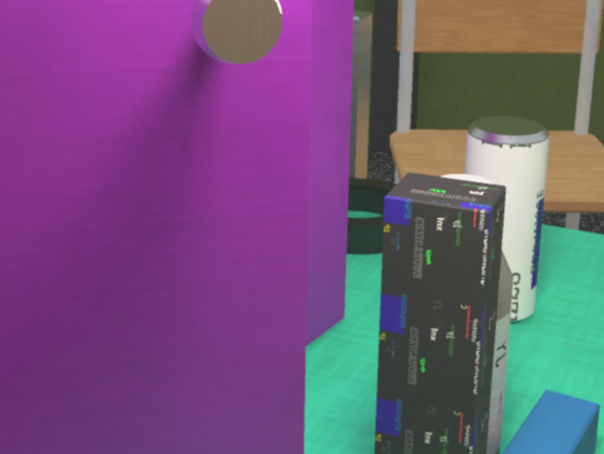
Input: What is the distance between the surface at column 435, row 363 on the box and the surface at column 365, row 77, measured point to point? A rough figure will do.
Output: About 57in.
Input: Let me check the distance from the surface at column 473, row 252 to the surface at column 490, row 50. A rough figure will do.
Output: The distance is about 76in.
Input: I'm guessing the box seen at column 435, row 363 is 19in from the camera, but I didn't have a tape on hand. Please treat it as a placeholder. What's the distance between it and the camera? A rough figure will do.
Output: The depth is 20in.
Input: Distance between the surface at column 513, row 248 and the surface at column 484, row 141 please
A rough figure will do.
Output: Just about 3in.
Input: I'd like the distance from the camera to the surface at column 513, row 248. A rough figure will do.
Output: 29in, roughly.
